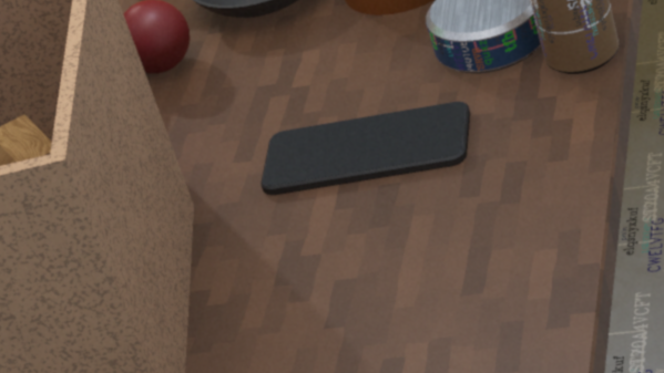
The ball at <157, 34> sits 1.77 m from the camera.
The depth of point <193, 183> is 1.66 m.
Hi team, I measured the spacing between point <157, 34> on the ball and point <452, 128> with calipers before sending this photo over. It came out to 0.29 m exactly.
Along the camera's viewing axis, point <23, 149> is 1.56 m out.
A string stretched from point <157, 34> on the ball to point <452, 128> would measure 0.29 m.
